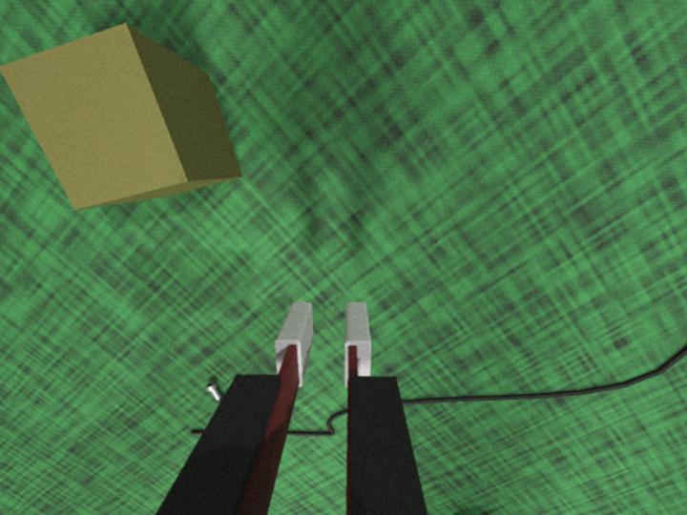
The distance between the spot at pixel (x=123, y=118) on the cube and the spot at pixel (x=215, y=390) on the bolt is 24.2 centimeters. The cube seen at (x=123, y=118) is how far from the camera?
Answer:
13 centimeters
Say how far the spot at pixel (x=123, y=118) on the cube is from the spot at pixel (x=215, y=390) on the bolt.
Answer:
24.2 centimeters
